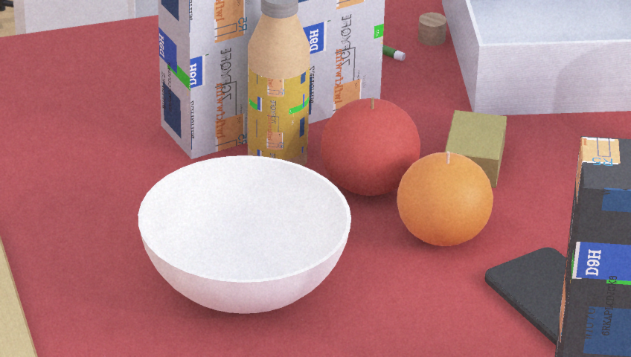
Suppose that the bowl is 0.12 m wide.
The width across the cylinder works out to 0.02 m.
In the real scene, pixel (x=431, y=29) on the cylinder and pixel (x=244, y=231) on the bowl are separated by 0.27 m, point to point.
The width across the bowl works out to 0.12 m.
